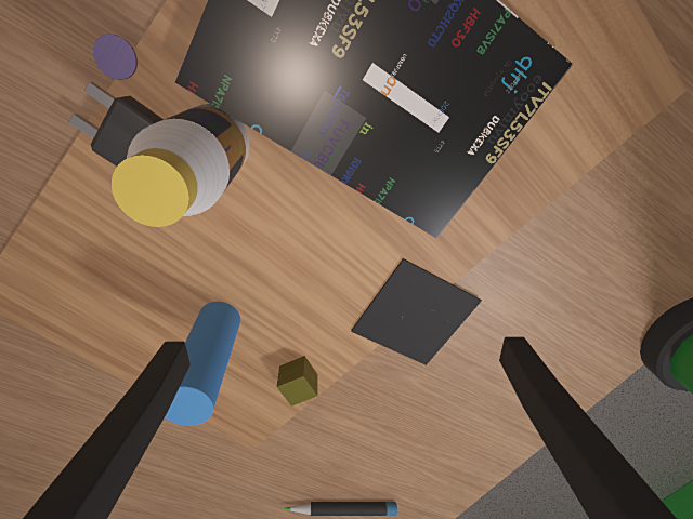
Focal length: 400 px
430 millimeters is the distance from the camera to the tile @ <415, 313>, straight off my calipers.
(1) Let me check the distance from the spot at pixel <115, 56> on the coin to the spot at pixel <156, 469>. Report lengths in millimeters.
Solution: 497 millimeters
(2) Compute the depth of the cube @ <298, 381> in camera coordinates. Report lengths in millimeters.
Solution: 427 millimeters
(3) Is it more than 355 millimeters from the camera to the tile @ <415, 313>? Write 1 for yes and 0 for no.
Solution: 1
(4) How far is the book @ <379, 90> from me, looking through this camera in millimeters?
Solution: 308 millimeters
